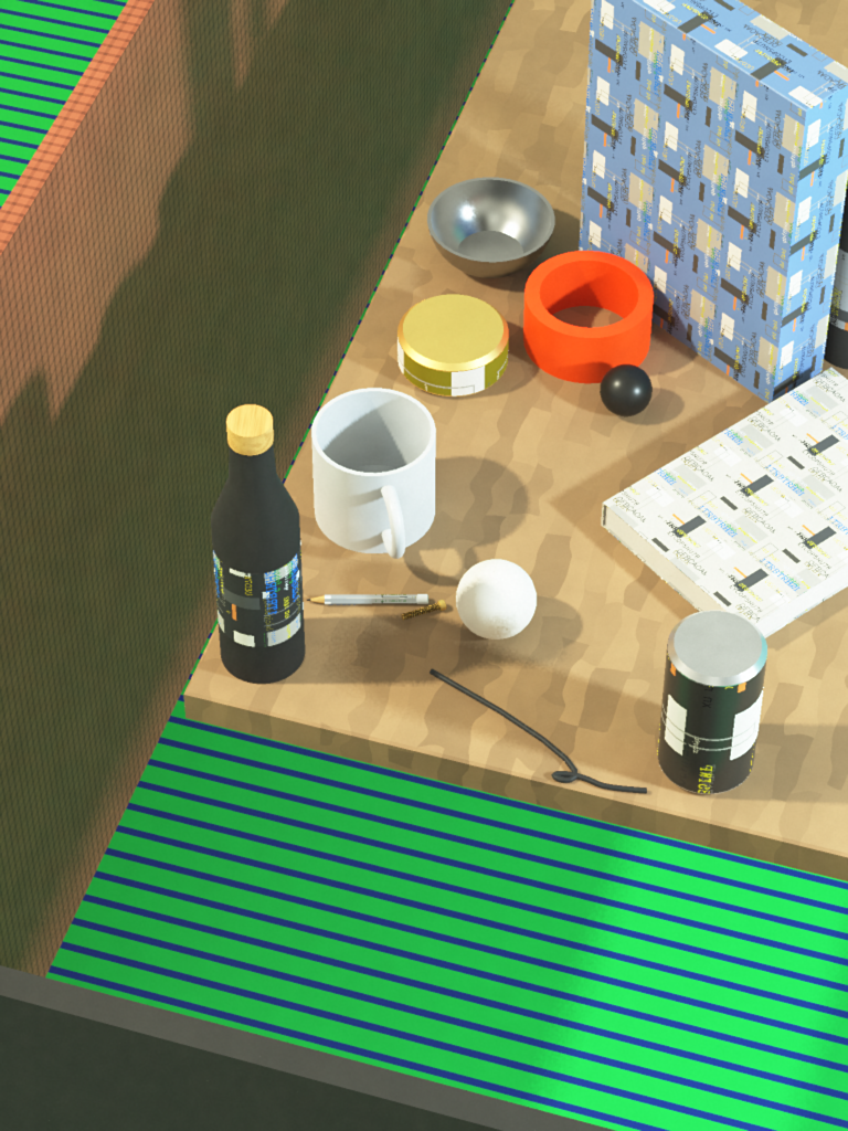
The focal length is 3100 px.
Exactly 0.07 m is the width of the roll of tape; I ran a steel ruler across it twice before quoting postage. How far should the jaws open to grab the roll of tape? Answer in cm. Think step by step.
Physical size = 7.0 cm (your figure)
There's nothing to calculate: the width is 7.0 cm.
